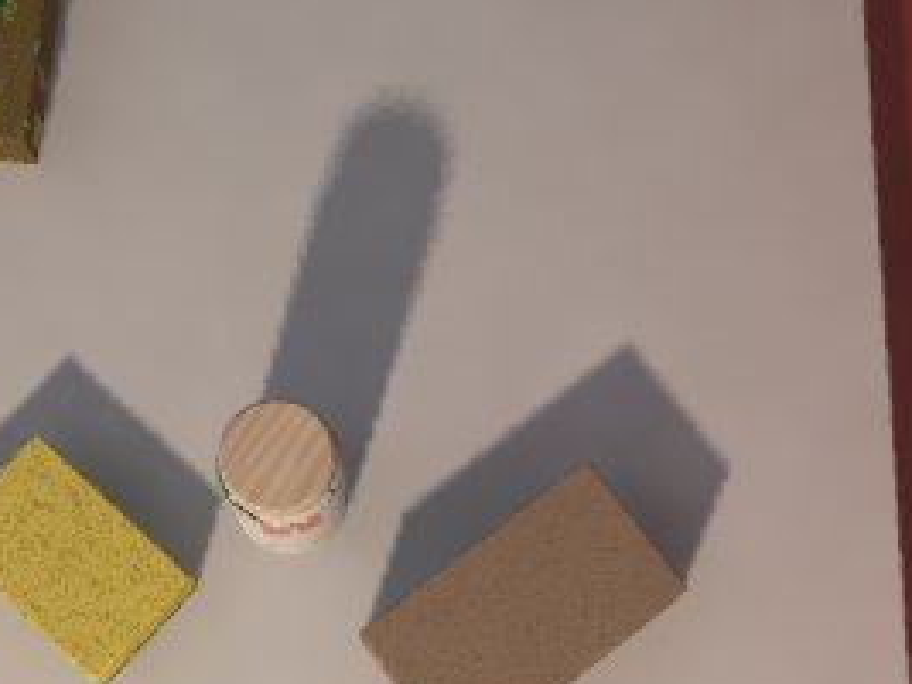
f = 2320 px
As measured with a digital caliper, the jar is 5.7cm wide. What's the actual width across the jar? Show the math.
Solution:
Actual size = 5.7 cm, as given
Answer: 5.7 cm
